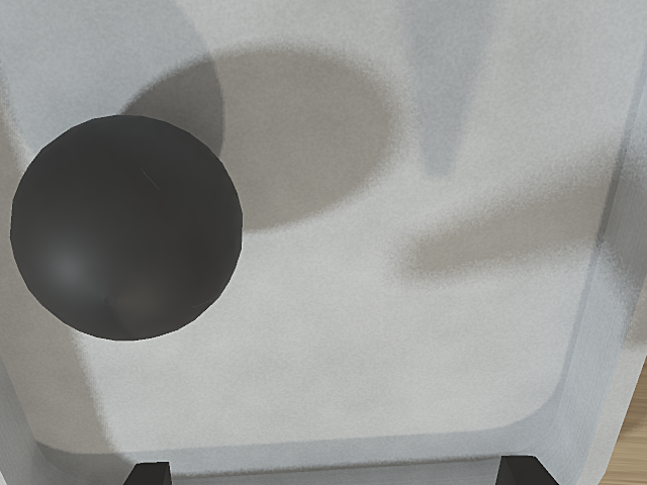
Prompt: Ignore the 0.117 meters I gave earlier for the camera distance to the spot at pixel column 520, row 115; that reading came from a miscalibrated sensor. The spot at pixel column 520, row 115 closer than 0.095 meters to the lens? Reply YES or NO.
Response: NO

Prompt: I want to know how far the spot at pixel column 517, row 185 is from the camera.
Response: 0.158 meters

